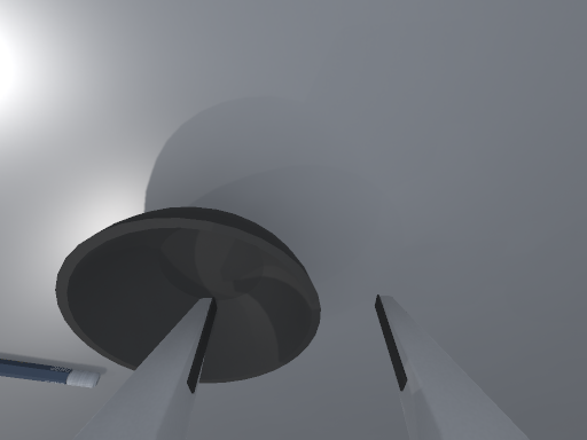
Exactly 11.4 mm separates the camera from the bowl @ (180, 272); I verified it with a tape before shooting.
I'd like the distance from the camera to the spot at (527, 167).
about 9.9 centimetres

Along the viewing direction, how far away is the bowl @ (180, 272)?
It looks closer to 11.4 centimetres, so I'd double-check that 11.4 mm.

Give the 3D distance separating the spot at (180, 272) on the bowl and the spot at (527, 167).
about 13.7 centimetres

